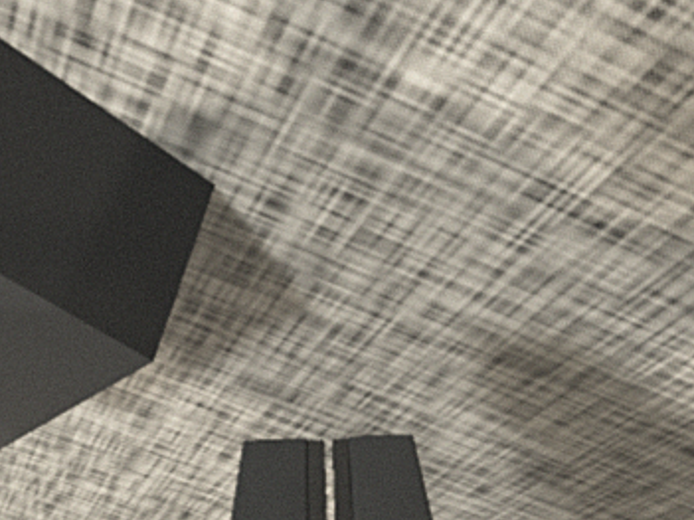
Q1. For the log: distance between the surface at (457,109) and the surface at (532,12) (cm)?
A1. 1.8 cm

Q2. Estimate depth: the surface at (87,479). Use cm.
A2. 23.2 cm

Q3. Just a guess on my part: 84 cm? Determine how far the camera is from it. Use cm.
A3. 23.2 cm

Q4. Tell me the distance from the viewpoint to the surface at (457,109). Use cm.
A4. 11.8 cm

